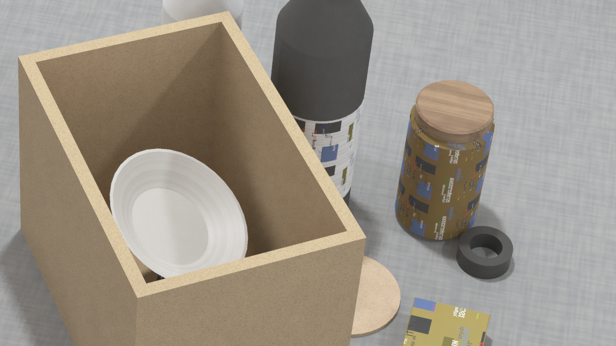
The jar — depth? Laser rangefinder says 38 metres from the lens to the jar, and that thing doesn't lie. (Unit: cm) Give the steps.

38 metres can't be right, so I'll go by the picture.
True size ≈ 7.9 cm
Edge pixels: (404, 152), (486, 166)
Size in the image = √((486 − 404)² + (166 − 152)²) = 83 px
Focal length ≈ 2060 px
Depth = focal length × true size ÷ size in the image = 2060 × 7.9 ÷ 83 = 196.1 cm
